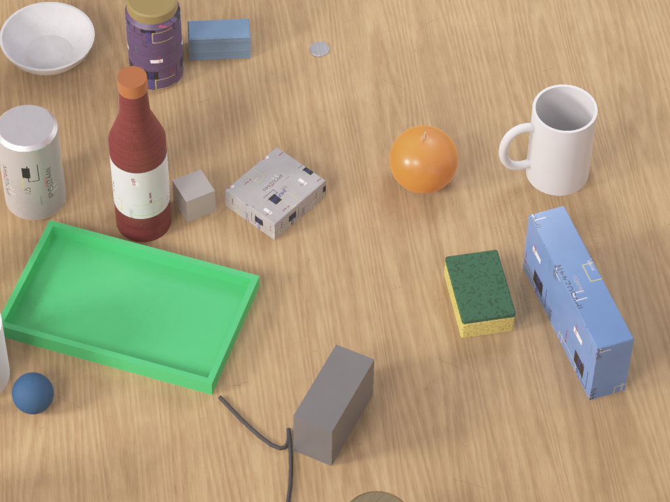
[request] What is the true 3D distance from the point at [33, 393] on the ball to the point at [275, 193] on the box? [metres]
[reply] 0.36
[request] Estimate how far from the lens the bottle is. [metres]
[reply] 2.53
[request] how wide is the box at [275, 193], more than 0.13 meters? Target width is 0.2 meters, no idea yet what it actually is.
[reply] no
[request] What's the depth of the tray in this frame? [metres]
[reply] 2.57
